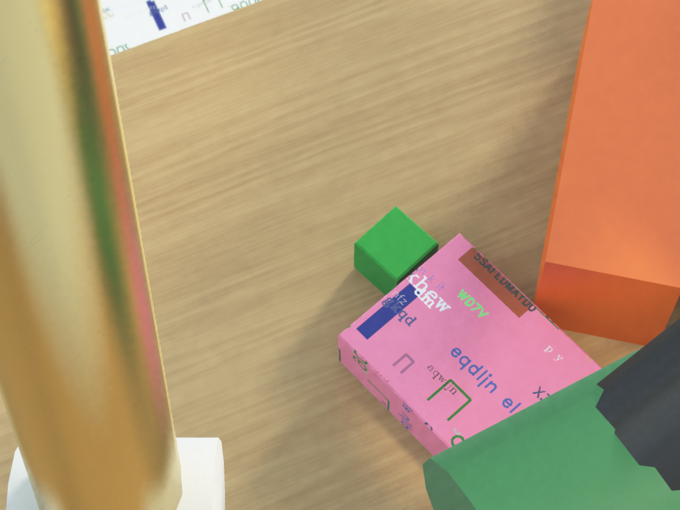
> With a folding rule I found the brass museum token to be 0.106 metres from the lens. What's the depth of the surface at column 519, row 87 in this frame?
0.78 metres
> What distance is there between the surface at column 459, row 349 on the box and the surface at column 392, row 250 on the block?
0.054 metres
